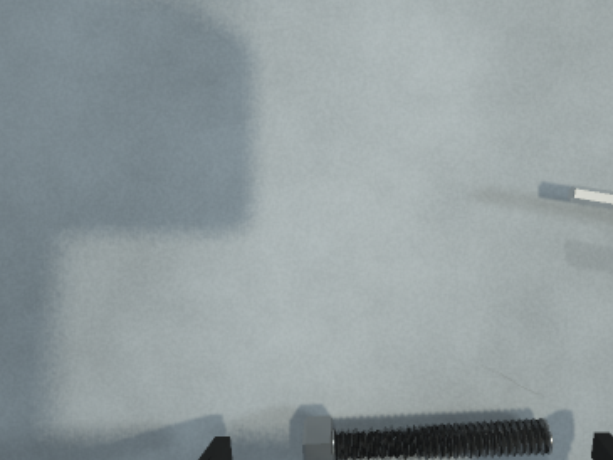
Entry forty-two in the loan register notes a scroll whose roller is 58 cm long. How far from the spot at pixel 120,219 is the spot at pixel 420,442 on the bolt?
around 8.6 cm
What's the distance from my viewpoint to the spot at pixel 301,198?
around 12.4 cm
